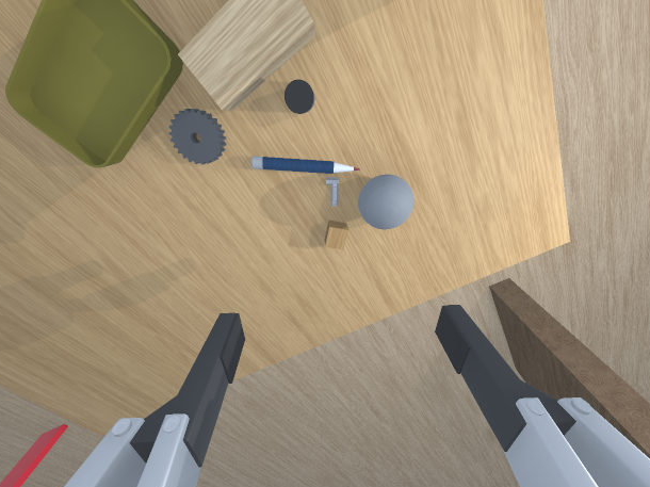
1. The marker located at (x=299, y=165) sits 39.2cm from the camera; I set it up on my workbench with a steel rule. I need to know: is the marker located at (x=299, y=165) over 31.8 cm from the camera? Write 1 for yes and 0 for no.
1
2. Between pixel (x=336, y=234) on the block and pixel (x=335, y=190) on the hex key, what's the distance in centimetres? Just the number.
7.6
